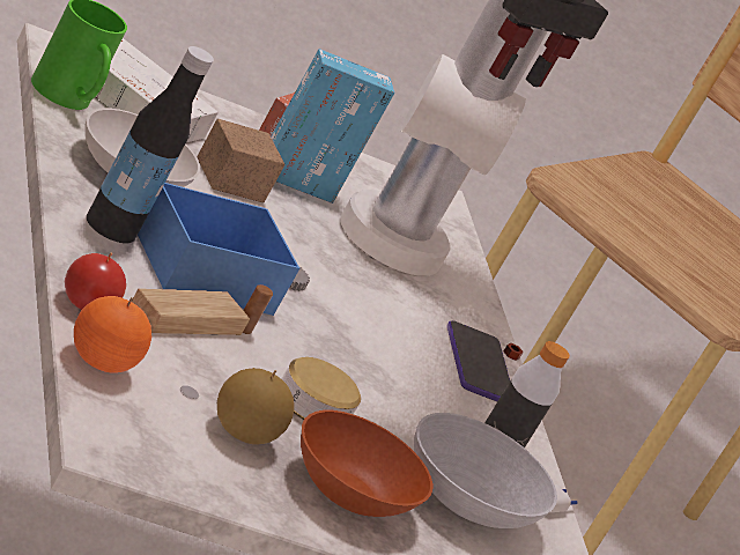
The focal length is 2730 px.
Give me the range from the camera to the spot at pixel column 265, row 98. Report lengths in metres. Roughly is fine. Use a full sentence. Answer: The depth at the spot at pixel column 265, row 98 is 5.1 metres.
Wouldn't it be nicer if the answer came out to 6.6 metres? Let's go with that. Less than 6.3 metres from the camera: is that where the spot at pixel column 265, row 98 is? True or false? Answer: True
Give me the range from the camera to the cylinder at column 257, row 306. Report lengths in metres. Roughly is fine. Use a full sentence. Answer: The distance from the camera to the cylinder at column 257, row 306 is 2.9 metres.
